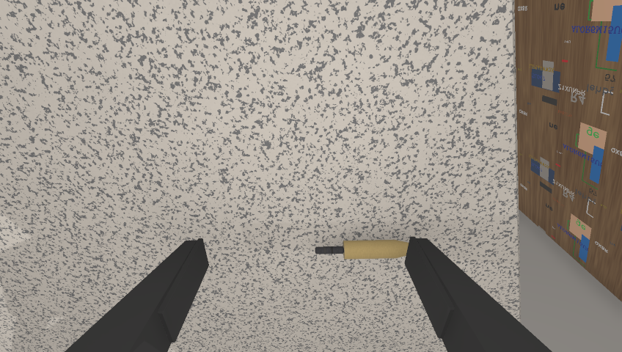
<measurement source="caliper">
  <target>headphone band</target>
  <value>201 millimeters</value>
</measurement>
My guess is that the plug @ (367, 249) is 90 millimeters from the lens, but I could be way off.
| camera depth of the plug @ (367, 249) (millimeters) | 123 |
